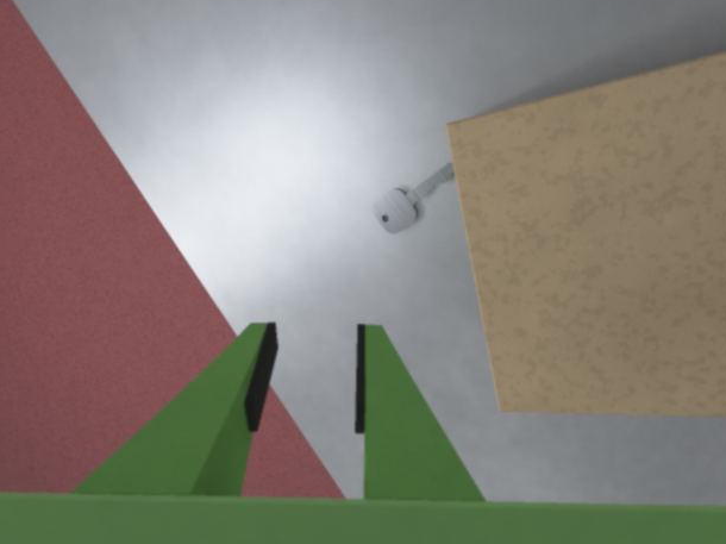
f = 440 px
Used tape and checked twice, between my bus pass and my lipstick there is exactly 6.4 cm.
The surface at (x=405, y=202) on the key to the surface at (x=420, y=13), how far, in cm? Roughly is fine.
Approx. 9 cm
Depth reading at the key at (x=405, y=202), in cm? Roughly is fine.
Approx. 23 cm
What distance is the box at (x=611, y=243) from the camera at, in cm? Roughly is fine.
Approx. 16 cm
